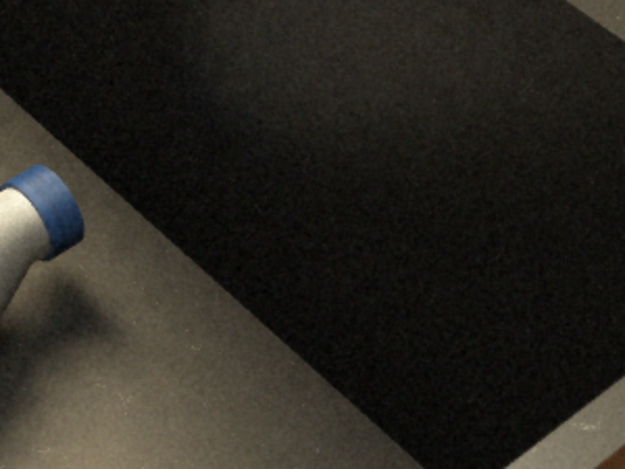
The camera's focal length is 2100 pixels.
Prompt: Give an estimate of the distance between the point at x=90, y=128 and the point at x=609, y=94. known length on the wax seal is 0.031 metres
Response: 0.274 metres.

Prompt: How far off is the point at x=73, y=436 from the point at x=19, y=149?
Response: 0.131 metres.

